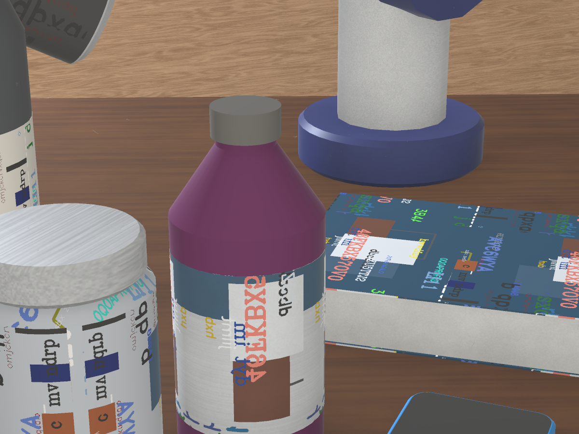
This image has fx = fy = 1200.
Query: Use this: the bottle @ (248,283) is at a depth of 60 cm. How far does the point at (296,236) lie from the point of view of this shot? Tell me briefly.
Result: Depth: 60.1 cm.
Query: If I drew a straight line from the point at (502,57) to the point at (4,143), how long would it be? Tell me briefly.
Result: Straight line: 470.1 cm.
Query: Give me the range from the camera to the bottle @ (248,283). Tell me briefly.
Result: Depth: 60 cm.
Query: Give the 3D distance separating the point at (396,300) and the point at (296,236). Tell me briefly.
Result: 17 cm
